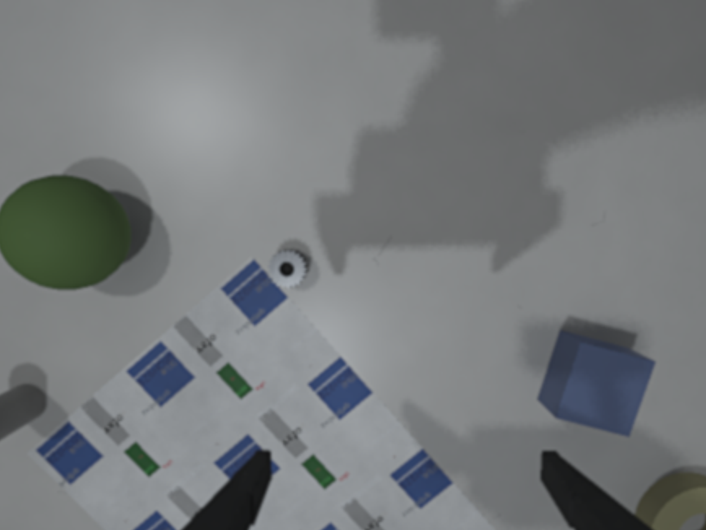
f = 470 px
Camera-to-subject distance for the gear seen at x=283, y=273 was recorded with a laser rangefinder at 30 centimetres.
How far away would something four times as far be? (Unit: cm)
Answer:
120 centimetres
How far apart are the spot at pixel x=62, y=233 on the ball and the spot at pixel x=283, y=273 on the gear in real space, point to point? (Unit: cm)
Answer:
12 centimetres
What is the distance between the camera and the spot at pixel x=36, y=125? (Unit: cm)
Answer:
30.6 centimetres
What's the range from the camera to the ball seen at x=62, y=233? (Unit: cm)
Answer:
24.9 centimetres
